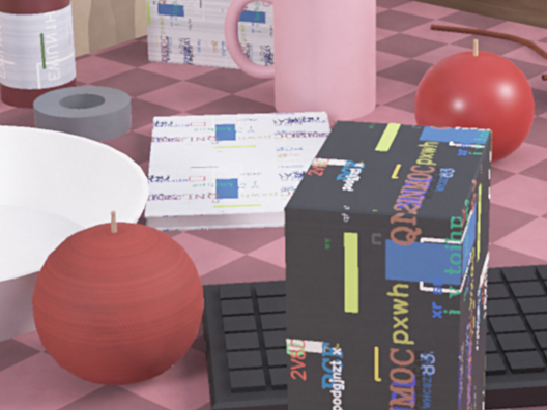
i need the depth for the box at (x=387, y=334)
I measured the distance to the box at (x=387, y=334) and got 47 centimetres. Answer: The camera depth at the box at (x=387, y=334) is 47 centimetres.
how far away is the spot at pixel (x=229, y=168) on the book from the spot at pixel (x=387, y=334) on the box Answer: Straight-line distance, the spot at pixel (x=387, y=334) on the box to the spot at pixel (x=229, y=168) on the book: 36.6 centimetres.
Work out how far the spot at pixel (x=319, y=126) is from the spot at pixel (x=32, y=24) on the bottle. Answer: Straight-line distance, the spot at pixel (x=32, y=24) on the bottle to the spot at pixel (x=319, y=126): 17.8 centimetres.
